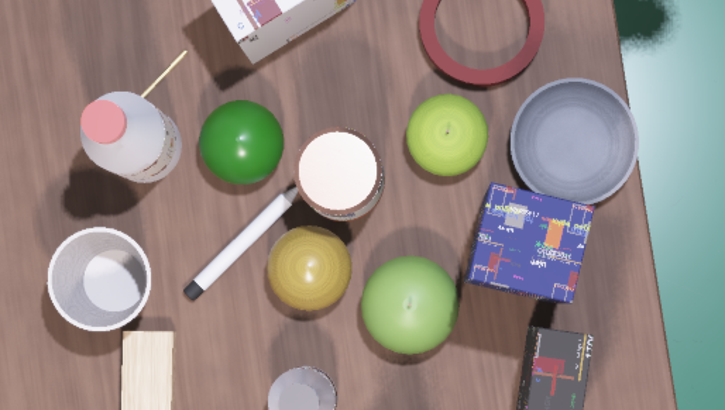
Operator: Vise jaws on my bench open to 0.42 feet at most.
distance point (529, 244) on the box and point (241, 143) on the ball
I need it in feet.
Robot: 0.9 feet
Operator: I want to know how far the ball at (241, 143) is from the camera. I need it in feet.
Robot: 5.7 feet
